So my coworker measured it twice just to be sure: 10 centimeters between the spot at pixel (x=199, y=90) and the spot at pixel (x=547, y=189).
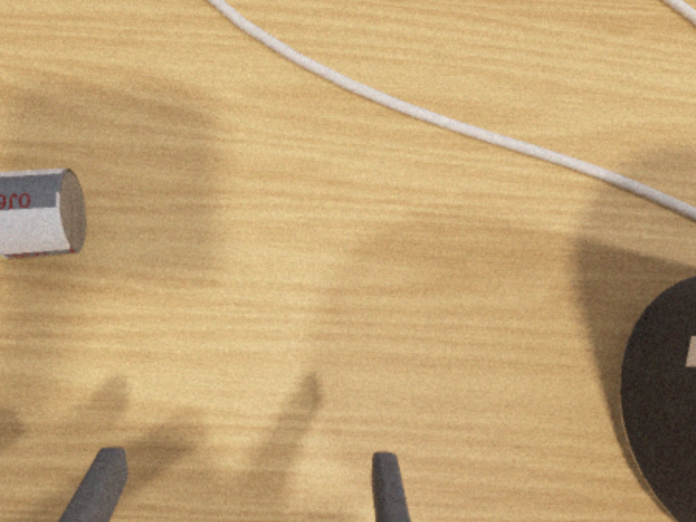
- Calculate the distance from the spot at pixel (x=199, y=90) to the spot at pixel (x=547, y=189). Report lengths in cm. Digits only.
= 10
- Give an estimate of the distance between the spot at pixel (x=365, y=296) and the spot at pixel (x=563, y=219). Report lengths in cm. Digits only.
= 6
